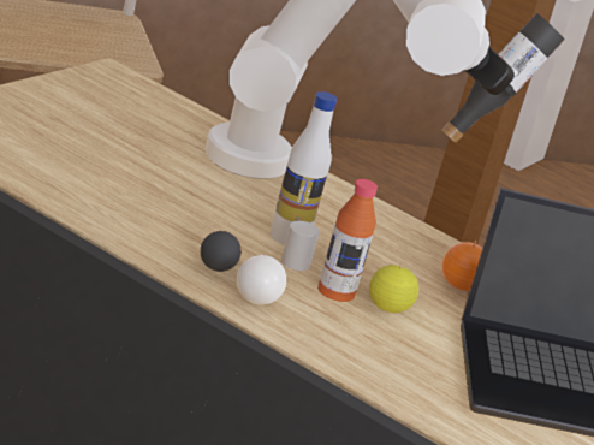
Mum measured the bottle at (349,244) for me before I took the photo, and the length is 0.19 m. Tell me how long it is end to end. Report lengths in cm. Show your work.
Real size = 19.0 cm (given)
Answer: 19.0 cm
